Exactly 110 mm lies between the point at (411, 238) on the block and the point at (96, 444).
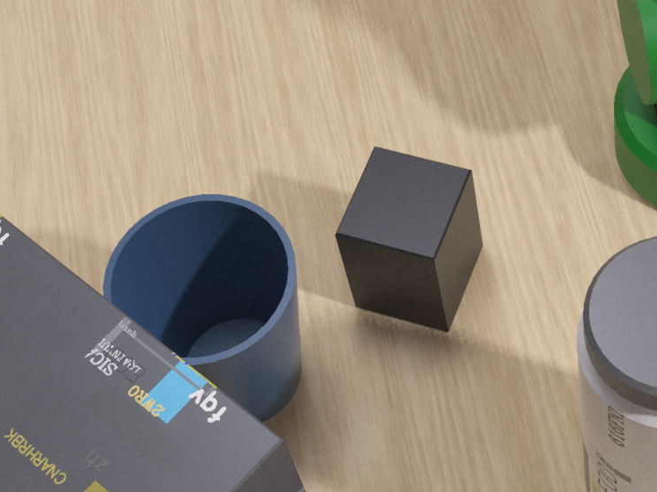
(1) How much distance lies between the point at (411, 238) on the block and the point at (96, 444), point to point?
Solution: 110 mm
